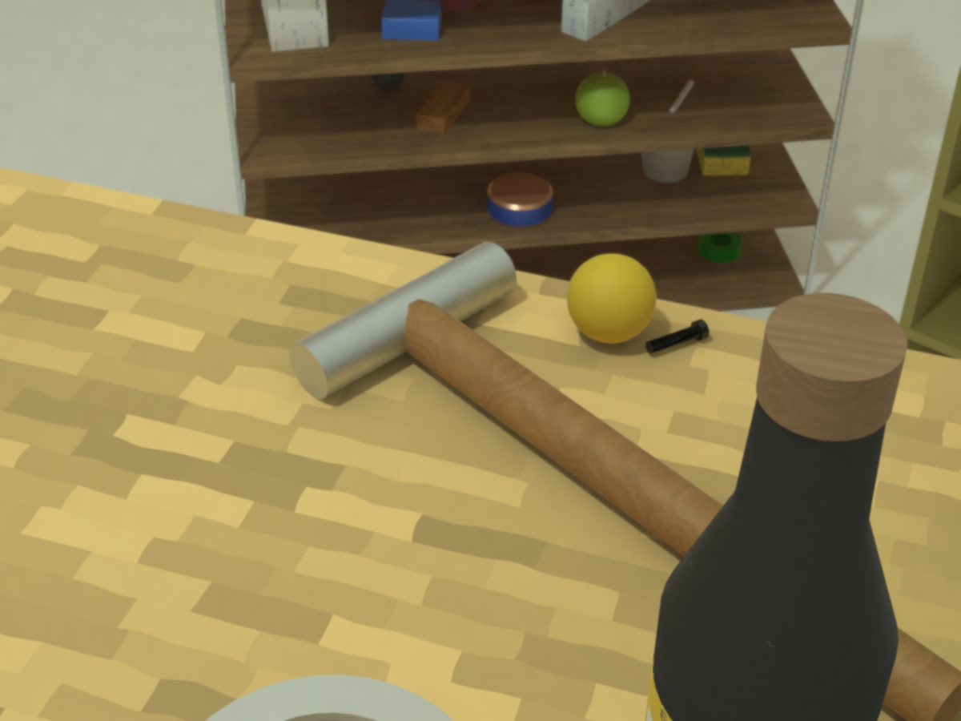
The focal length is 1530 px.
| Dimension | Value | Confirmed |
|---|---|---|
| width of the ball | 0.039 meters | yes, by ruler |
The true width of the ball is 0.039 meters.
